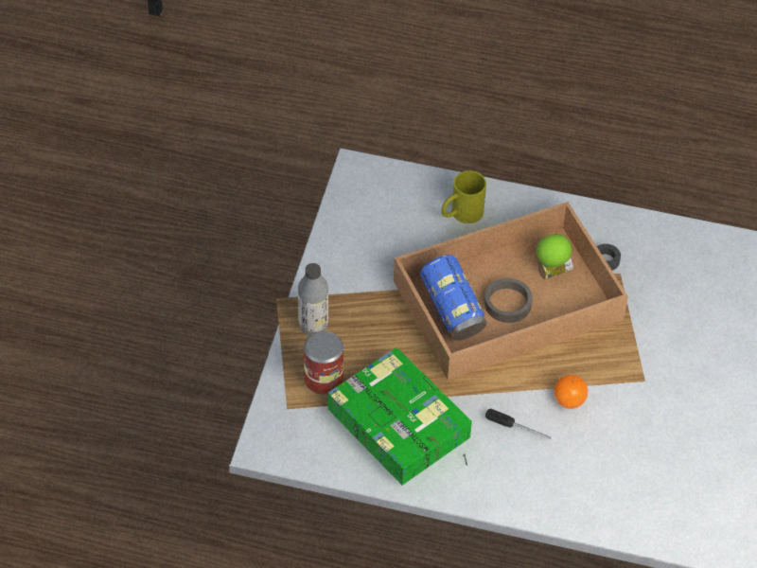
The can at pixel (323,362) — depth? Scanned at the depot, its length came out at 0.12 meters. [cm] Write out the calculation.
Real span ≈ 12.0 cm, as given
Endpoints: (323, 331), (323, 394)
Span in the image = 394 - 331 = 63 px
Focal length ≈ 2000 px
Distance from the camera = focal length × real span / span in the image = 2000 × 12.0 / 63 = 381.0 cm
